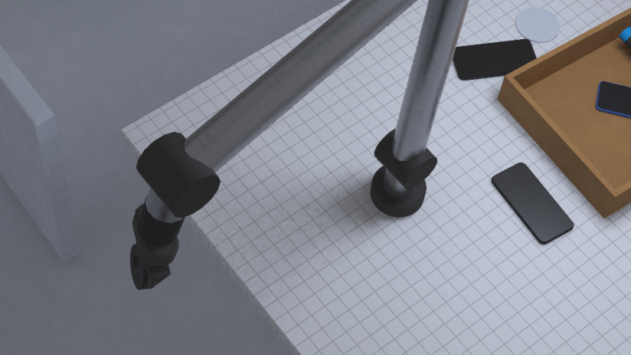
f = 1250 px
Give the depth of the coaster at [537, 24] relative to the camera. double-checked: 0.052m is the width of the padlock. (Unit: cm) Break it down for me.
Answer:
Physical size ≈ 8.6 cm
Opposite edges: (515, 24), (559, 24)
Size in the image = 559 − 515 = 44 px
Distance = focal length × physical size / size in the image = 1250 × 8.6 / 44 = 244.3 cm
